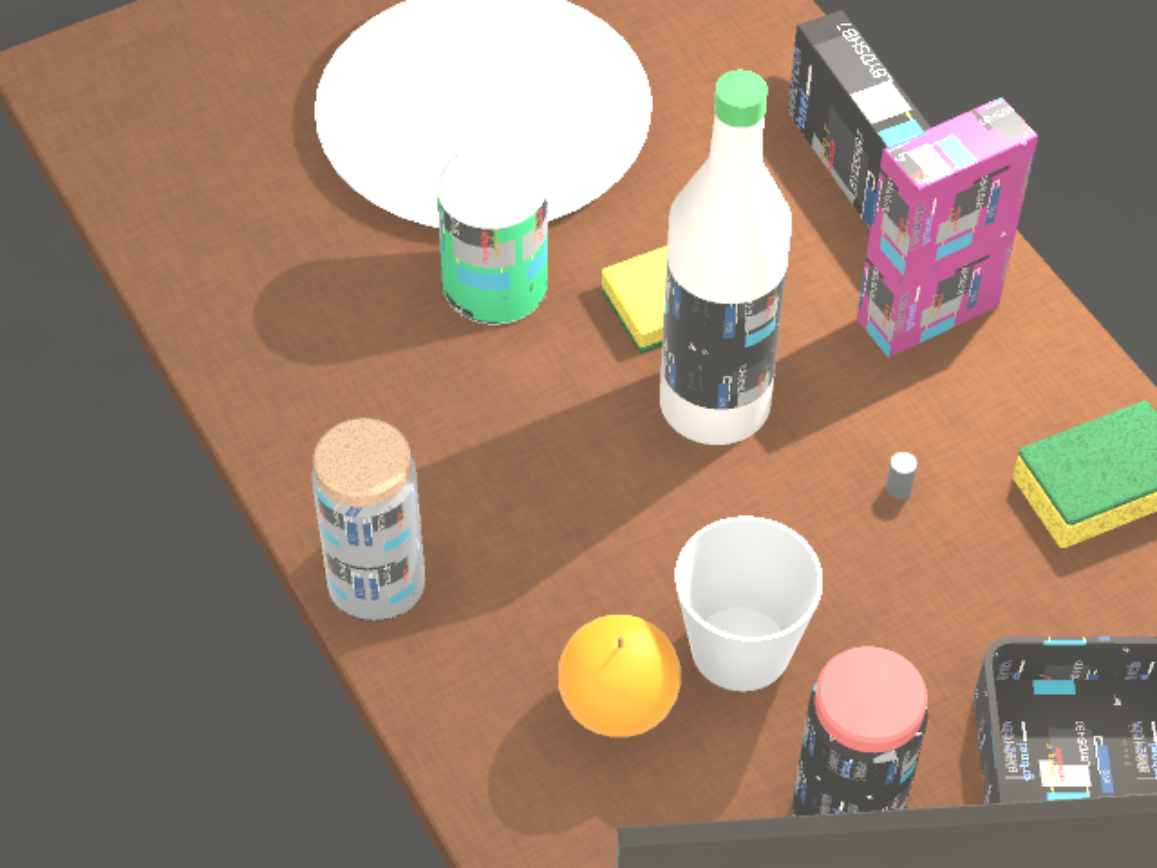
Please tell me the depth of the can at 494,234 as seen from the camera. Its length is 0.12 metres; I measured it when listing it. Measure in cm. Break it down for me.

Actual size = 12.0 cm, as given
Edge pixels: (491, 145), (491, 322)
Size in the image = 322 - 145 = 177 px
Focal length ≈ 2390 px
Depth = focal length × actual size / size in the image = 2390 × 12.0 / 177 = 162.0 cm
